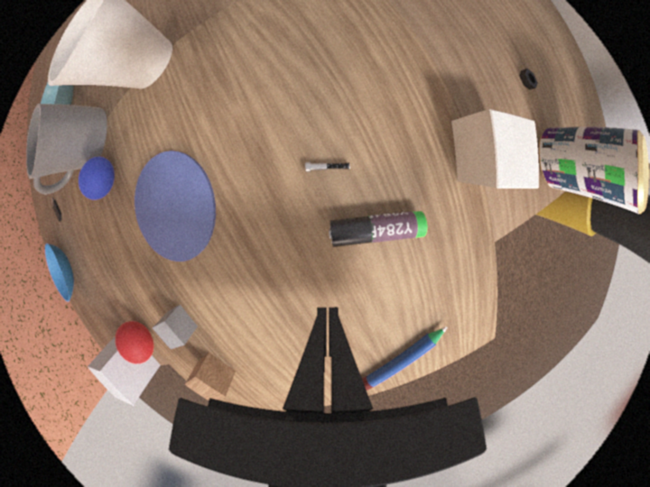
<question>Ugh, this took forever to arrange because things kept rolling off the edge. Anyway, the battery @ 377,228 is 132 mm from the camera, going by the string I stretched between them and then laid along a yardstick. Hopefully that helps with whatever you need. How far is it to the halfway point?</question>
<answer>66 mm</answer>
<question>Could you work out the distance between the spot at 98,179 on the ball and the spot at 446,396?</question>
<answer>2682 mm</answer>
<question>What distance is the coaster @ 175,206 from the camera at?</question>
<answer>142 mm</answer>
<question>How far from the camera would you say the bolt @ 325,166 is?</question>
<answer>131 mm</answer>
